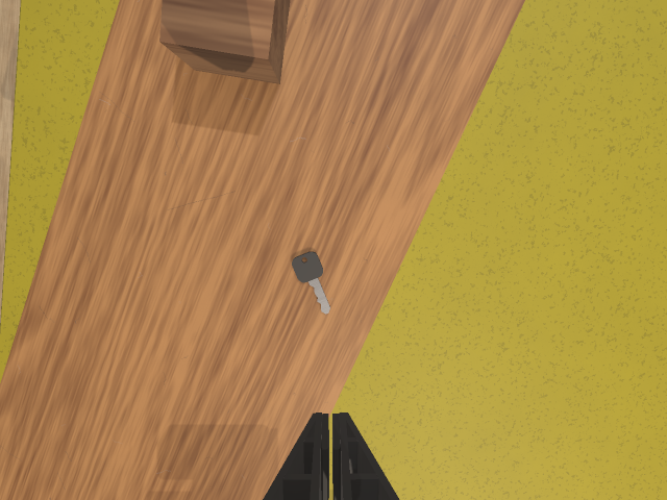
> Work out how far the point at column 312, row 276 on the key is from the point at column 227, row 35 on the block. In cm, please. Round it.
15
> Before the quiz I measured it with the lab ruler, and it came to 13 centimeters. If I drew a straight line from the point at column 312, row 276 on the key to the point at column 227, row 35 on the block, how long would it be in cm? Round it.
13
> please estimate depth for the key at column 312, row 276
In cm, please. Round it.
24
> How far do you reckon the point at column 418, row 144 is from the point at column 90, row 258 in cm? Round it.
20
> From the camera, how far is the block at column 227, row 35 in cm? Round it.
17
